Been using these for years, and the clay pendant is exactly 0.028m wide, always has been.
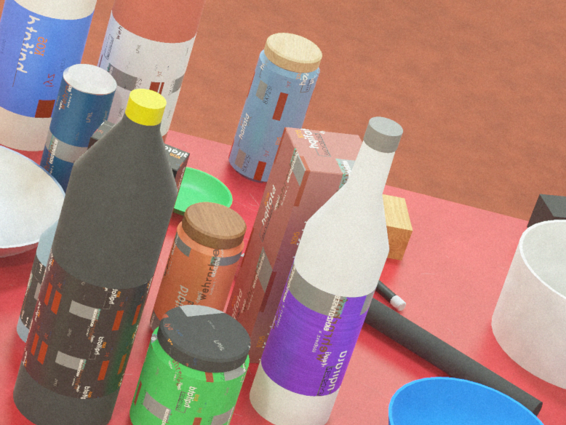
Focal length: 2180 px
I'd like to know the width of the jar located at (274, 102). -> 0.06m.
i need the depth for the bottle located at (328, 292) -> 1.88m.
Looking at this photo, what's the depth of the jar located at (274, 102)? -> 2.25m.
